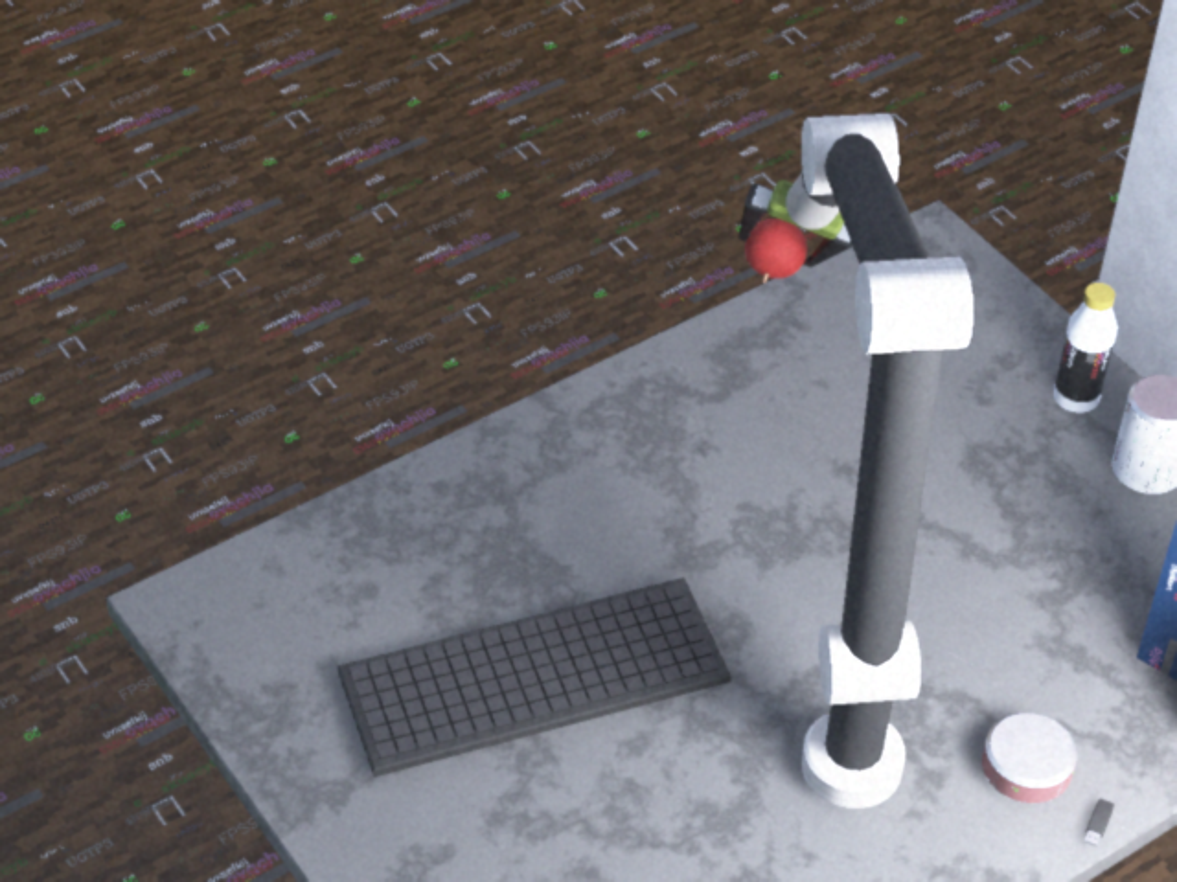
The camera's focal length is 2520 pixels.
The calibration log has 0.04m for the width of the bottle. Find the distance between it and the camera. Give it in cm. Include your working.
True size = 4.0 cm (given)
Edge pixels: (1066, 342), (1109, 352)
Apparent size = √((1109 − 1066)² + (352 − 342)²) = 44 px
Depth = focal length × true size / apparent size = 2520 × 4.0 / 44 = 229.1 cm
